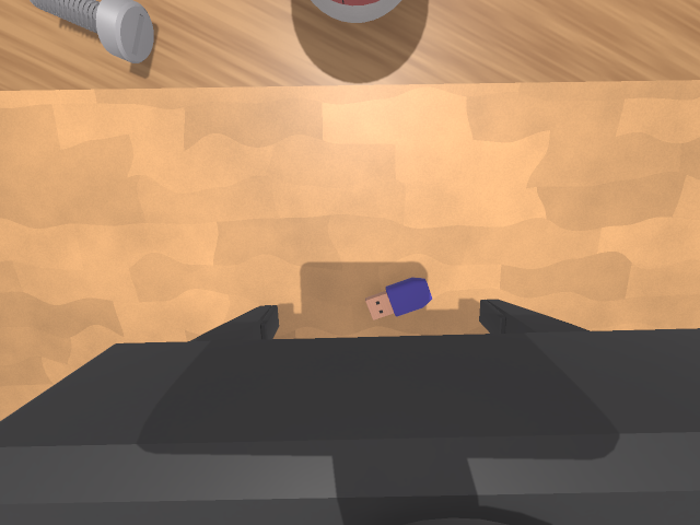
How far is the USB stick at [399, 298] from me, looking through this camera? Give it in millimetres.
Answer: 165 mm or so.
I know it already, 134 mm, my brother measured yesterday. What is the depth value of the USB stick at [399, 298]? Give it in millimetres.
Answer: I'll go with the given 134 mm.
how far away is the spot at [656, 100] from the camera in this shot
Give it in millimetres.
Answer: 120 mm.
